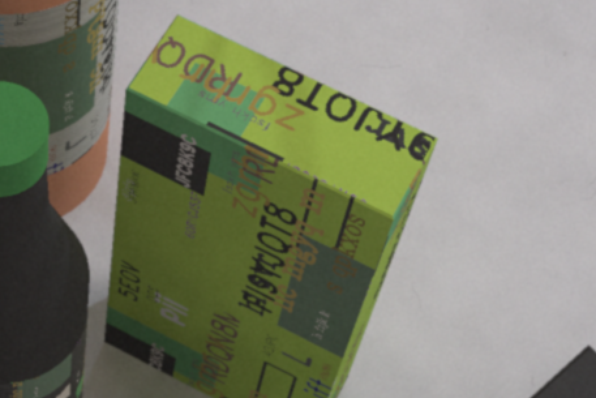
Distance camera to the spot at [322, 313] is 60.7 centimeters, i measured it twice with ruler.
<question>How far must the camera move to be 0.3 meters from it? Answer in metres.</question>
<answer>0.307</answer>
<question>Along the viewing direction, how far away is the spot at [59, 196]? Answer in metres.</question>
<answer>0.723</answer>
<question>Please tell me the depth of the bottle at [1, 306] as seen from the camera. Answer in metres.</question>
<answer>0.537</answer>
